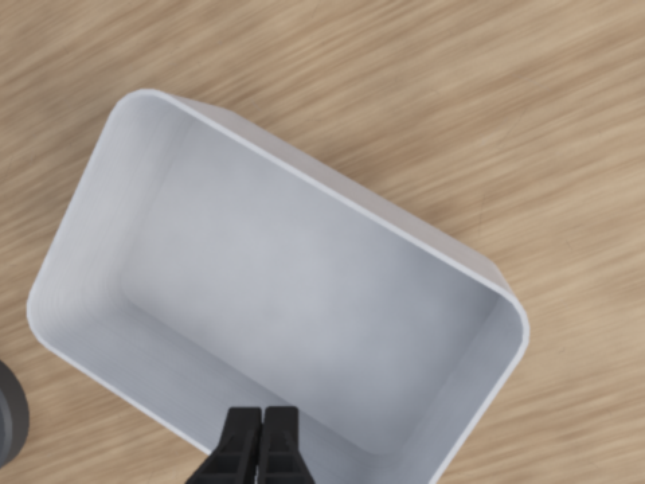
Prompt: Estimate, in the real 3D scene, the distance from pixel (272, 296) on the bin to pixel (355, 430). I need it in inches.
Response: 3.7 inches

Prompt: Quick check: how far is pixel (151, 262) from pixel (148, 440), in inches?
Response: 4.6 inches

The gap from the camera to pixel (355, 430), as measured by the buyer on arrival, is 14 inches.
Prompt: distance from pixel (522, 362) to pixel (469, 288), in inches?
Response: 2 inches

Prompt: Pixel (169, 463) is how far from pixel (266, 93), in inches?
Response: 9.7 inches

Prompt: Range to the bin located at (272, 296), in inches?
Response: 14 inches

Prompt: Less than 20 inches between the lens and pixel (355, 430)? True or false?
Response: true

